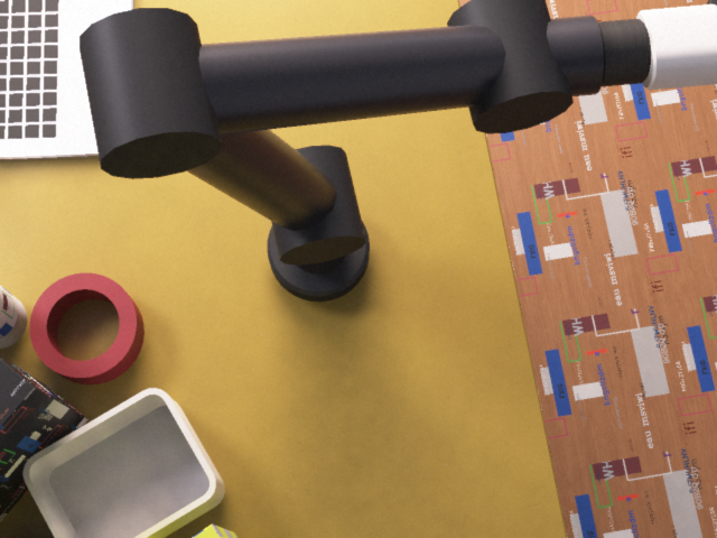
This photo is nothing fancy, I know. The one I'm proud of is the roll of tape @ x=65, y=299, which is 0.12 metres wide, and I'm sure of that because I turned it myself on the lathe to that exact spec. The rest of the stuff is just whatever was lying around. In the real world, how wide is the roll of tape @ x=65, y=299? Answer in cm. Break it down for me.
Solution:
Real size ≈ 12.0 cm (from the question)
So the width is 12.0 cm.
